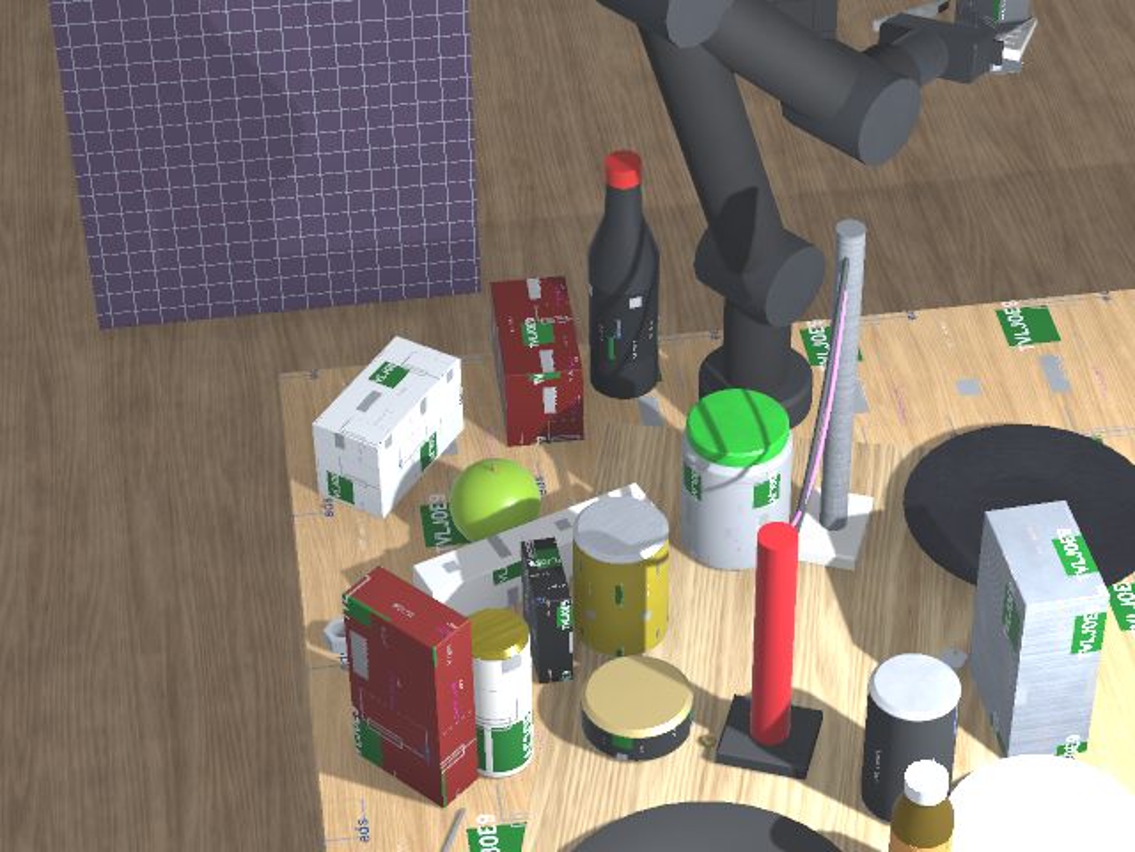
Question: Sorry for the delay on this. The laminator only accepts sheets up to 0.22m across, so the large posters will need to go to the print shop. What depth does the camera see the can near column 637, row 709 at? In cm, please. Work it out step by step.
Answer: Actual size ≈ 8.3 cm
Edges: (582, 708), (692, 708)
Size in the image = 692 - 582 = 110 px
Focal length ≈ 2930 px
Distance = focal length × actual size / size in the image = 2930 × 8.3 / 110 = 221.1 cm
